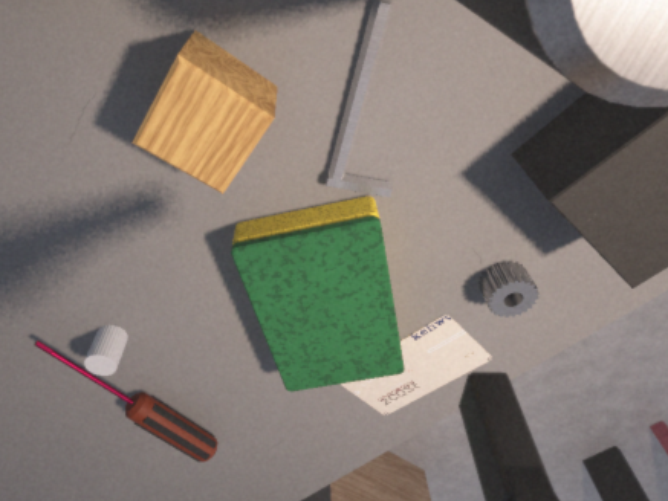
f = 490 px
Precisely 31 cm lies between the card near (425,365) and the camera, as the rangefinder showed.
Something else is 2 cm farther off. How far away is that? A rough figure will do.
It works out to 33 cm.
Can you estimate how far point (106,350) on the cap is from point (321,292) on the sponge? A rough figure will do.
I get 13 cm.
